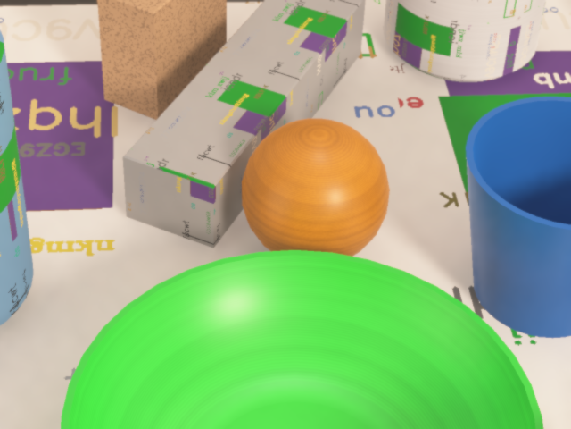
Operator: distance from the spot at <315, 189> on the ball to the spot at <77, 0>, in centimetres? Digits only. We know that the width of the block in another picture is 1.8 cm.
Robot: 196.1
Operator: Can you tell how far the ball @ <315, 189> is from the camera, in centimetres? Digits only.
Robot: 55.8
